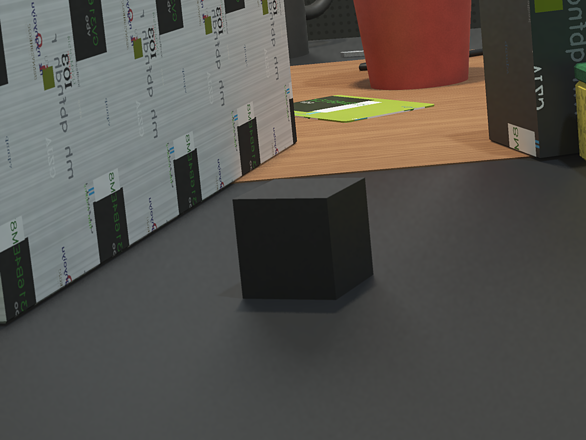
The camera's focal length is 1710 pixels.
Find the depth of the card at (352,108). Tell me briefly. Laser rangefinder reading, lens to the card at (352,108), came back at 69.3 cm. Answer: Depth: 69.3 cm.
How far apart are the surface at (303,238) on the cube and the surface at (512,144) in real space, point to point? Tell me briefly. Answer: I get 18.9 cm.
